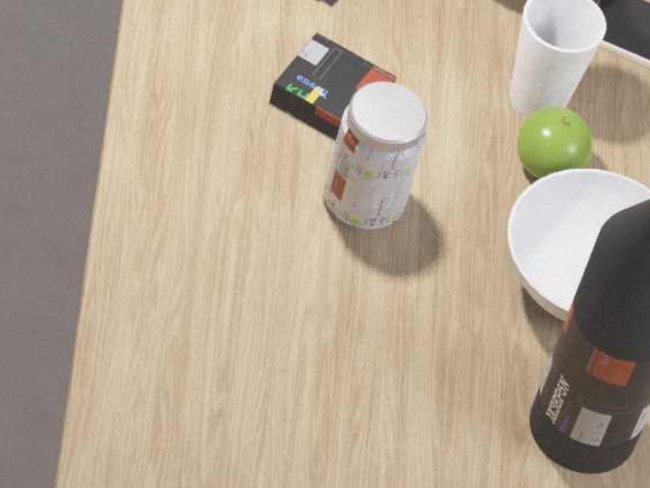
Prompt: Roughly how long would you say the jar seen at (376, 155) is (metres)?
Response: I'd say 0.13 meters.

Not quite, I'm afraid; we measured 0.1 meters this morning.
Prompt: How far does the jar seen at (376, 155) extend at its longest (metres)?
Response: It's 0.1 meters, as stated.

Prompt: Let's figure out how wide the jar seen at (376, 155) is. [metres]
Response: 0.05 meters

